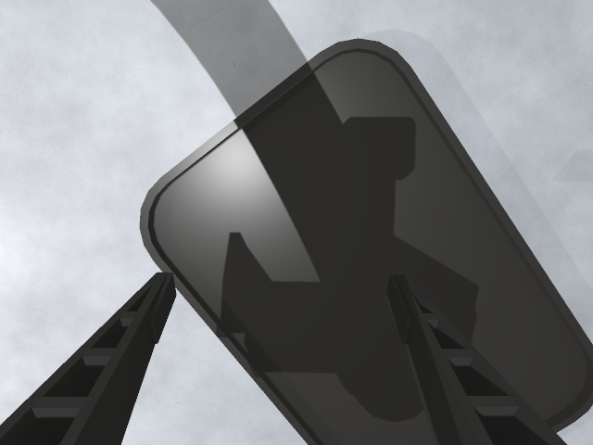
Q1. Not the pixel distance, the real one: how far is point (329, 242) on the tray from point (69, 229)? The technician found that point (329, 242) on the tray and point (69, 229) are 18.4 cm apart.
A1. From what you told me, 18.4 cm.

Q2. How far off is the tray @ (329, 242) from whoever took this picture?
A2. Depth: 26.4 cm.

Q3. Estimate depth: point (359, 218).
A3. The depth is 26.1 cm.

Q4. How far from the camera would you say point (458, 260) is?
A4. 26.6 cm.

